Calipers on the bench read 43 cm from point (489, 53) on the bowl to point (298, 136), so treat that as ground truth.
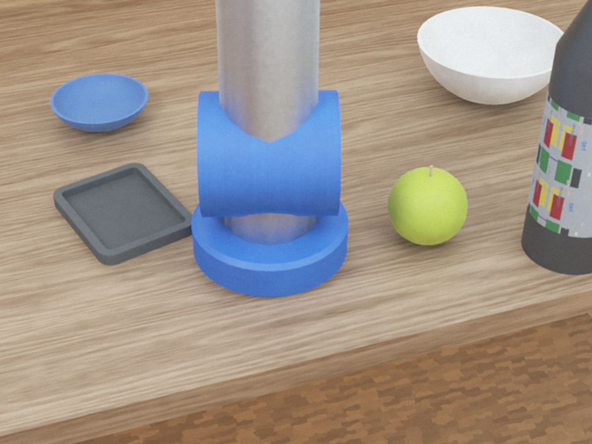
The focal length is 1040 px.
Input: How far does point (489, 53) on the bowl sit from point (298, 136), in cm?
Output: 43
